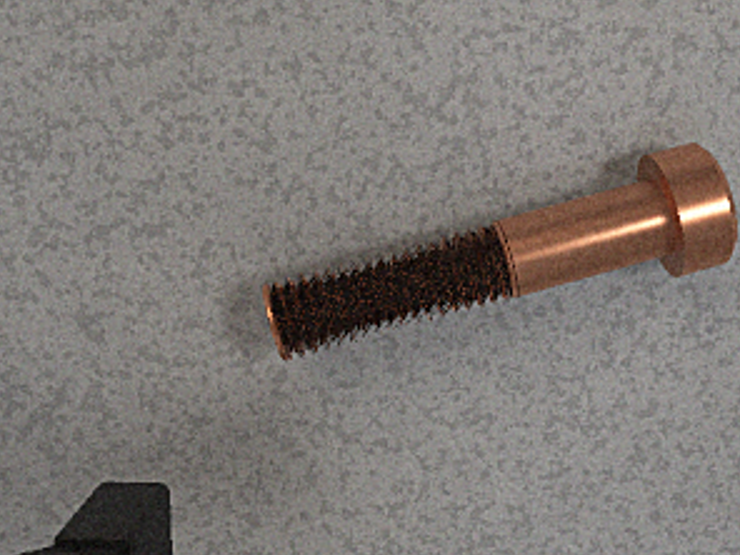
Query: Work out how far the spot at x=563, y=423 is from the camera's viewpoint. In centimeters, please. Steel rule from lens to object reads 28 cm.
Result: 28
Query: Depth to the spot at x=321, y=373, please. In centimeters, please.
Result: 26.9
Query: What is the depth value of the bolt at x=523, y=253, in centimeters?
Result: 23.7
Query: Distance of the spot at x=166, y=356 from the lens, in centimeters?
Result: 26.4
